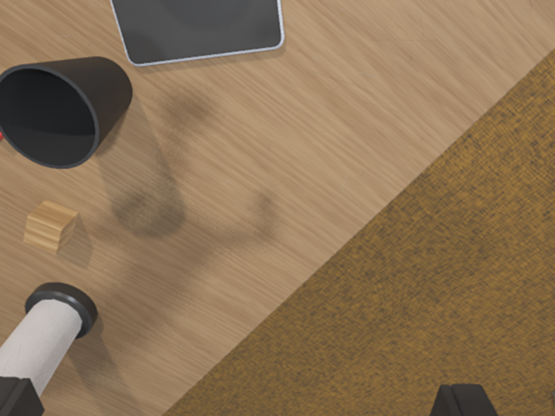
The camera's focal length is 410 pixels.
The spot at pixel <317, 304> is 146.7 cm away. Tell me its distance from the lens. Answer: Seen from the camera, the spot at pixel <317, 304> lies at a depth of 146.7 cm.
